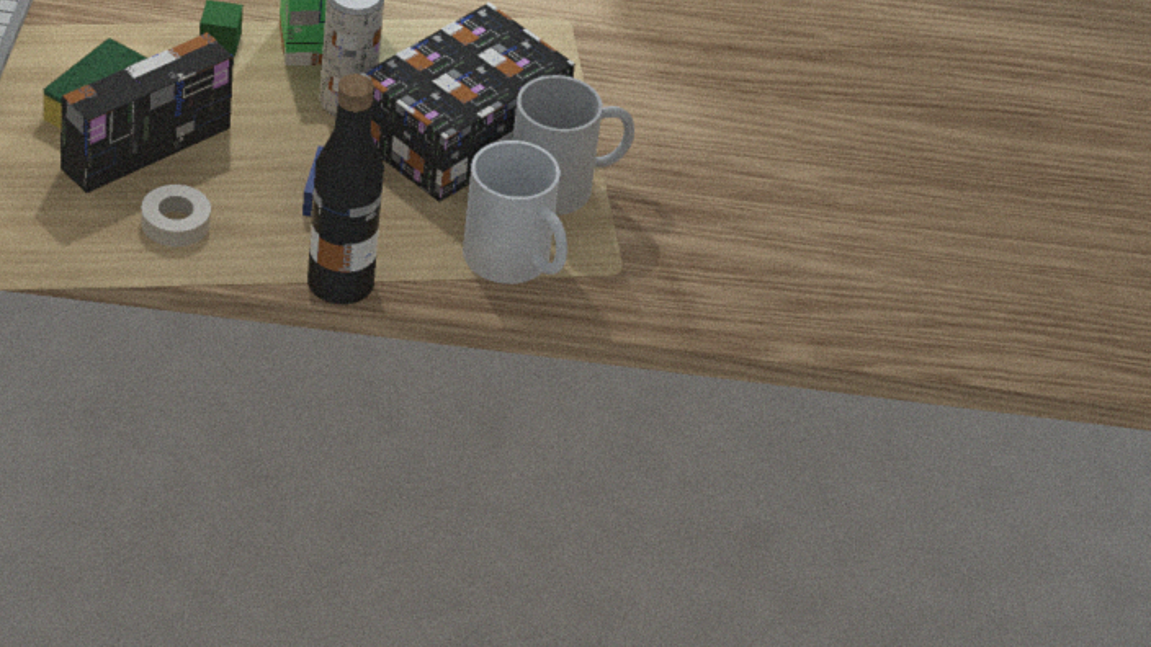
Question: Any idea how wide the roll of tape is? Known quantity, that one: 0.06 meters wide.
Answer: 0.06 meters.

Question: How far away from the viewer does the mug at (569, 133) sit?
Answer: 3.62 meters.

